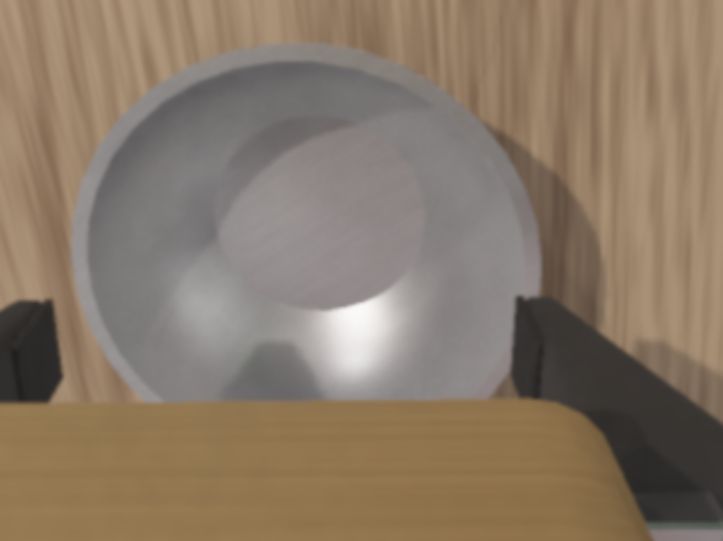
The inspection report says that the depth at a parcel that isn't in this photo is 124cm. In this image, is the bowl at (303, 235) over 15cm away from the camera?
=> Yes.
